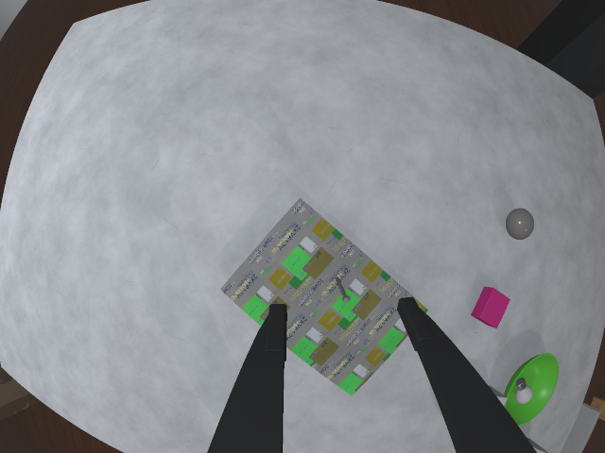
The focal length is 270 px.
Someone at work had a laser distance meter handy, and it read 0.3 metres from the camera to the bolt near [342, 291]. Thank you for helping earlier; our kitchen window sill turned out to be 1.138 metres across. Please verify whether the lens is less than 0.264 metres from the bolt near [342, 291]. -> nope
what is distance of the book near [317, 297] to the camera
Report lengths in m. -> 0.306 metres
